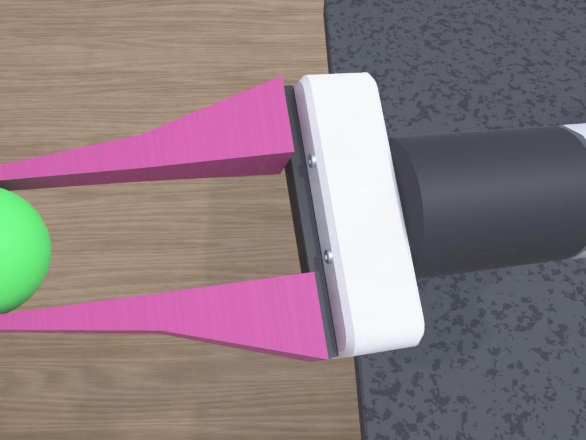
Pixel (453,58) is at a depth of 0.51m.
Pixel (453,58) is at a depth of 0.51m.
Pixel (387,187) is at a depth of 0.16m.
